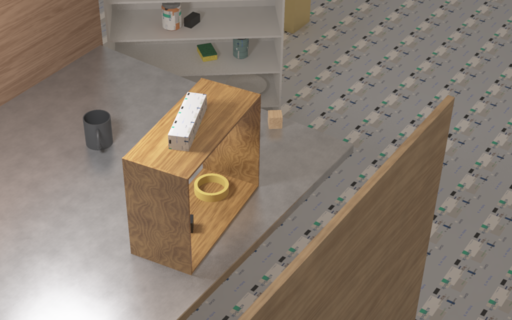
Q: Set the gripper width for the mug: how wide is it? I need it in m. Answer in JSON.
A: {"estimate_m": 0.08}
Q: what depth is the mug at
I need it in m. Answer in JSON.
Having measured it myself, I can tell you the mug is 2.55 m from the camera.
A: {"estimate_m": 2.55}
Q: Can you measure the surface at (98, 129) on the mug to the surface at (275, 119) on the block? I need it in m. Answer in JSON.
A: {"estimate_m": 0.52}
